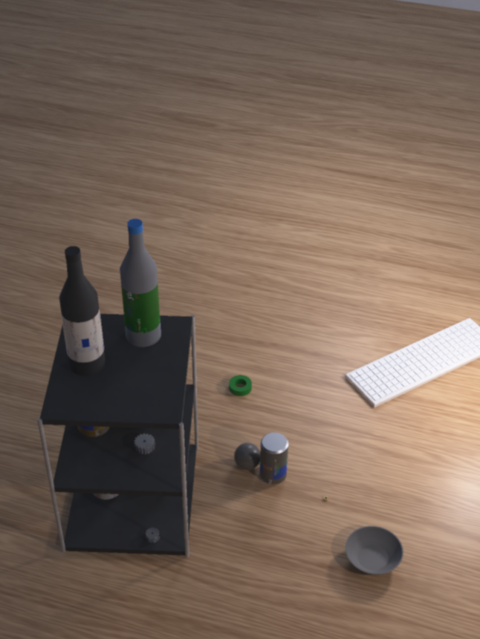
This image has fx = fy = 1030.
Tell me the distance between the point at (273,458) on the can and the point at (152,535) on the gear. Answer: 0.33 m
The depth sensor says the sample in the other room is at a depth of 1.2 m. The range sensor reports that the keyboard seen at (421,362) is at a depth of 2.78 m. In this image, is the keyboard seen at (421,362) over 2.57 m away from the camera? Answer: yes
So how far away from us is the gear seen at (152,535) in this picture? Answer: 2.34 m
